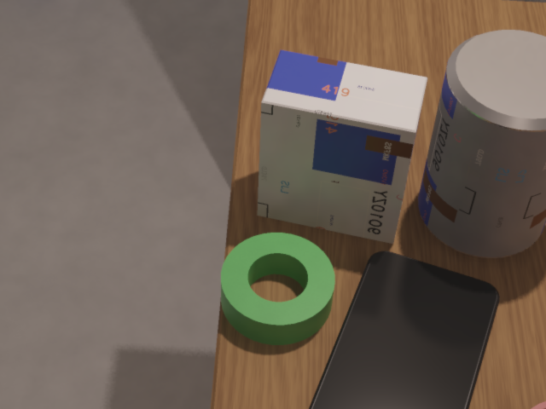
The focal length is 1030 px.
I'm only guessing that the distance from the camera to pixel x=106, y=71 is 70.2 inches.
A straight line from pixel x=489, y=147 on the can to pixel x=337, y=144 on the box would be 3 inches long.
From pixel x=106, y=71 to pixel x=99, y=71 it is 0.4 inches.
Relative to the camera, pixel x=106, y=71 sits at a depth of 61.2 inches.
